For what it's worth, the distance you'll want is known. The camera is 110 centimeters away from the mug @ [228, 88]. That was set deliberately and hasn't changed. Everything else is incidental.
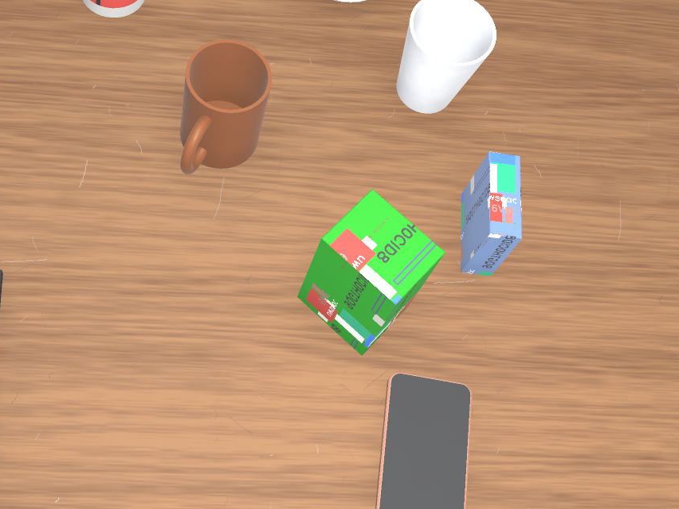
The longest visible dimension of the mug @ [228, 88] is 13.7 centimeters.
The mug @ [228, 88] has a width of 8.1 centimeters.
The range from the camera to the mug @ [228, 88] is 110 centimeters.
